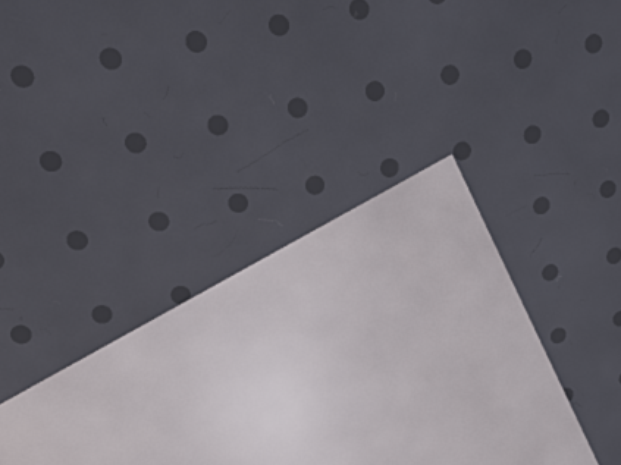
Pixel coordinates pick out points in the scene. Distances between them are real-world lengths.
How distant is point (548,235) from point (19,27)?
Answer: around 223mm
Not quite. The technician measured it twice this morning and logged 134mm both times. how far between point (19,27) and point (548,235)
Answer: 134mm
